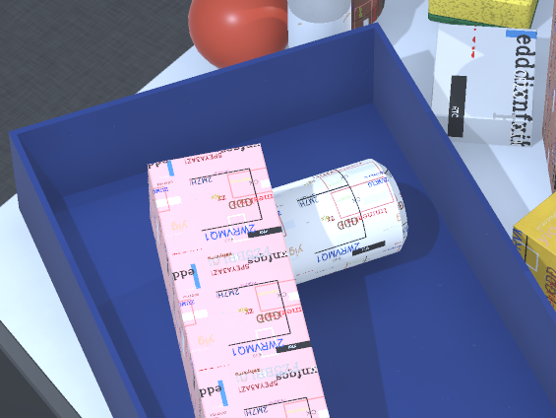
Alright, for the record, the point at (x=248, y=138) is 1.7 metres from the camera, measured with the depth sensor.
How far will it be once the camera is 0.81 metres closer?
0.89 metres
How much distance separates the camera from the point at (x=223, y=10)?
1.7 metres
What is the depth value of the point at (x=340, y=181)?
1.59 metres
